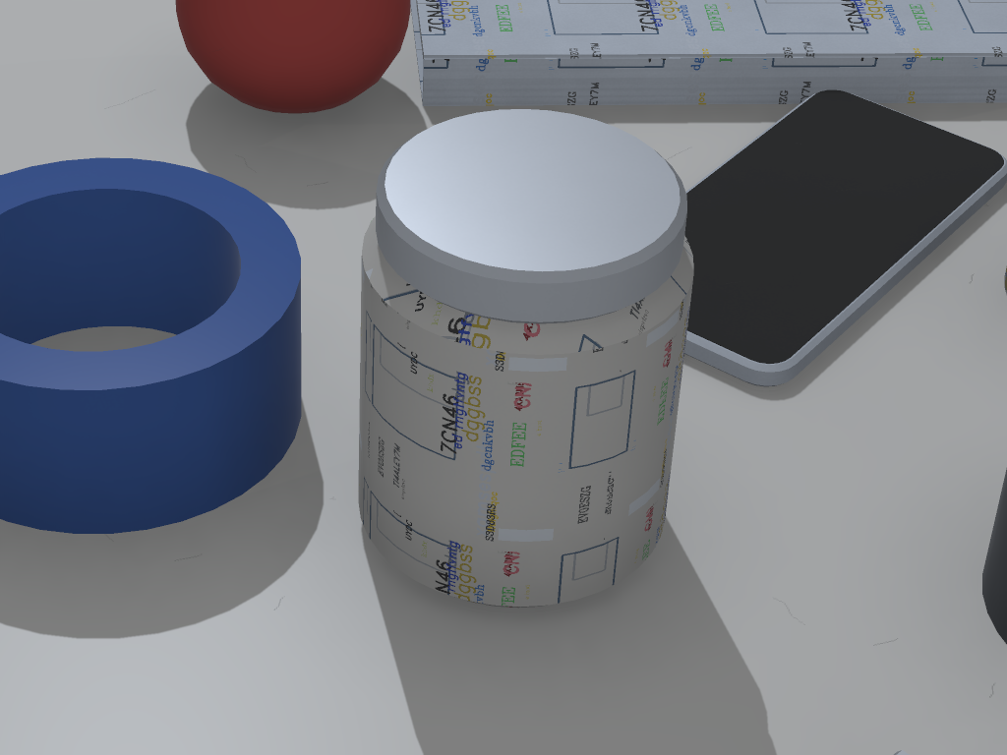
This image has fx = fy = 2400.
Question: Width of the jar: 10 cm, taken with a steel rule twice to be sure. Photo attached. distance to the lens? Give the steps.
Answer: True size ≈ 10.0 cm, as given
Endpoints: (360, 356), (682, 360)
Size in the image = √((682 − 360)² + (360 − 356)²) = 322 px
Depth = focal length × true size ÷ size in the image = 2400 × 10.0 ÷ 322 = 74.5 cm
